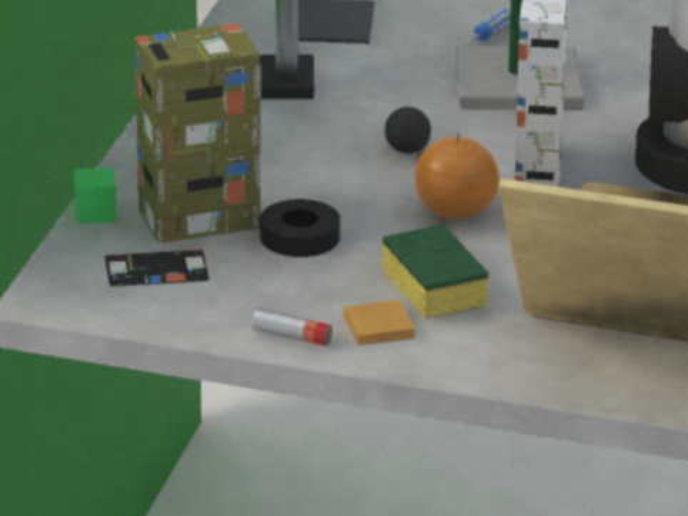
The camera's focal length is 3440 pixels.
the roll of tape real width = 0.07 m
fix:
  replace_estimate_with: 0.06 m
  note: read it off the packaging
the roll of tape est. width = 0.06 m
